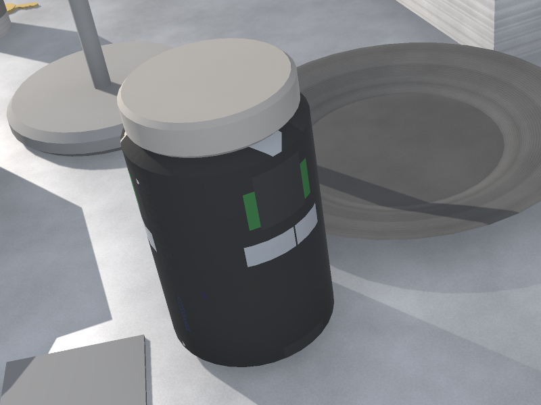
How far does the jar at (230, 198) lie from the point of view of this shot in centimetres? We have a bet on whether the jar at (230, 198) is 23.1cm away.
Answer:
31cm.
